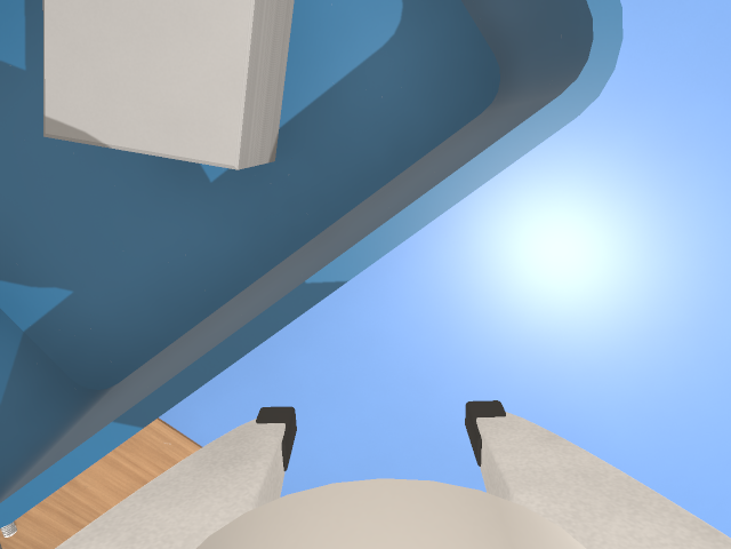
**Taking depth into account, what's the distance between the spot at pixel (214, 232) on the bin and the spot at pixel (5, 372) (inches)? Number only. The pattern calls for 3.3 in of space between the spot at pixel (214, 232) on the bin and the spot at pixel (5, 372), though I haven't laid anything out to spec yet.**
4

